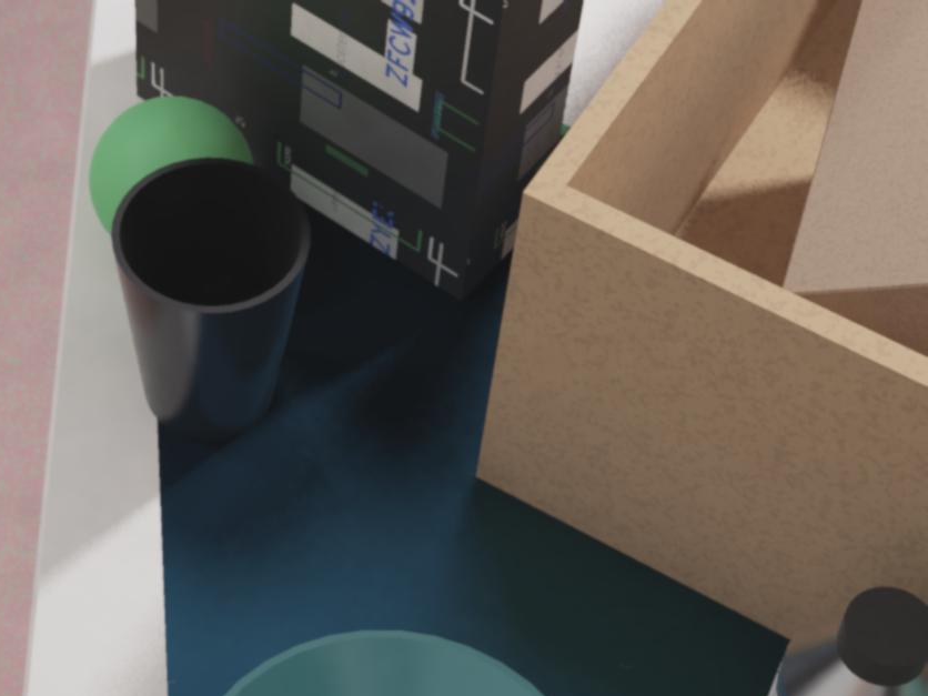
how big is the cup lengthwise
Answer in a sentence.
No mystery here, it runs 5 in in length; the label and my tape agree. It's 5 in long.
